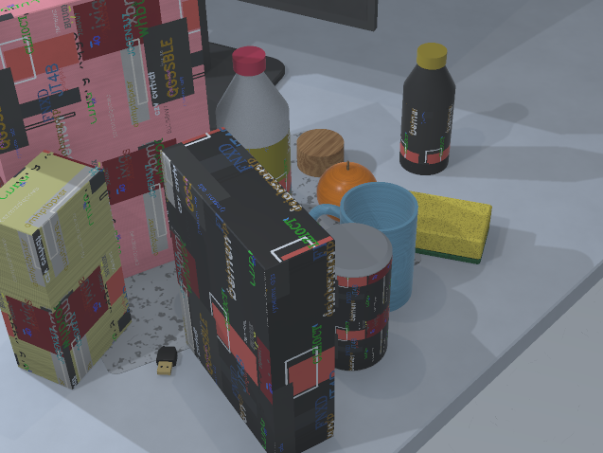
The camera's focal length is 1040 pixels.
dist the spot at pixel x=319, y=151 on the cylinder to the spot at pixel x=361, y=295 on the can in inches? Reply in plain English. It comes to 11.8 in.
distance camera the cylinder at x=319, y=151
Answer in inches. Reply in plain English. That's 43.8 in.
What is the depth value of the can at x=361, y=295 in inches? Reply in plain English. The camera is 33.4 in from the can at x=361, y=295.
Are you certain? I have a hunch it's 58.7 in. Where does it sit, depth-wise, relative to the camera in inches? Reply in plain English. I'd say 33.4 in.
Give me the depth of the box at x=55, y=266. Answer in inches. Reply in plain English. Estimated at 32.4 in.
